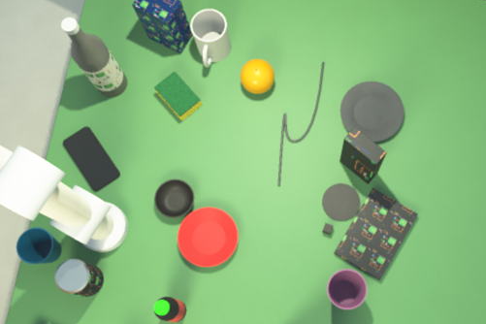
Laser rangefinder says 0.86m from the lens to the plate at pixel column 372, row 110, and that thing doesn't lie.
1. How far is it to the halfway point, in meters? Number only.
0.43
